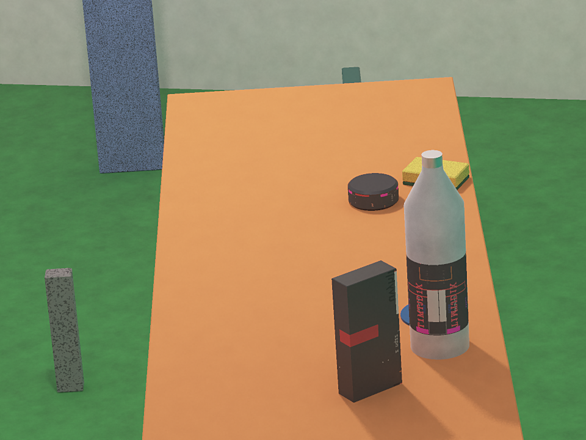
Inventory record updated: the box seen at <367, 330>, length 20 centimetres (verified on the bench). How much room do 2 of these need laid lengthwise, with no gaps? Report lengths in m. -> 0.4m.
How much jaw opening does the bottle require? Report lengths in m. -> 0.09m.
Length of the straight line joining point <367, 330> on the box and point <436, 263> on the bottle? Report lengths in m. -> 0.16m.
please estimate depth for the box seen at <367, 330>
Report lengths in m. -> 3.85m.
